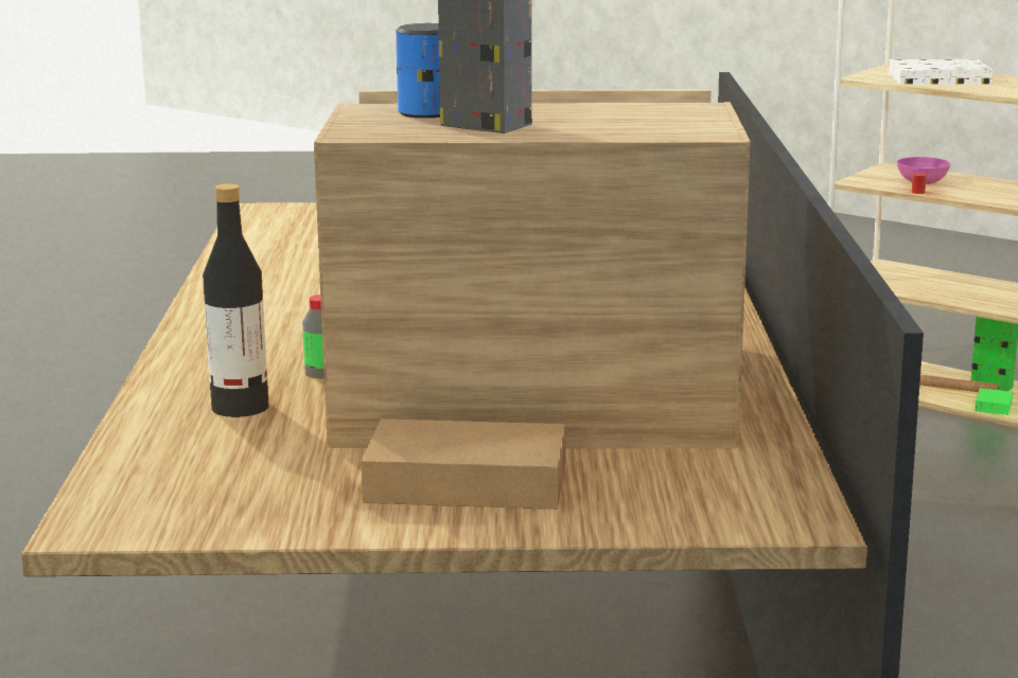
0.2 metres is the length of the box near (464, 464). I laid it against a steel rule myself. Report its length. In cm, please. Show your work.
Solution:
Real span ≈ 20.0 cm (as stated)
Answer: 20.0 cm
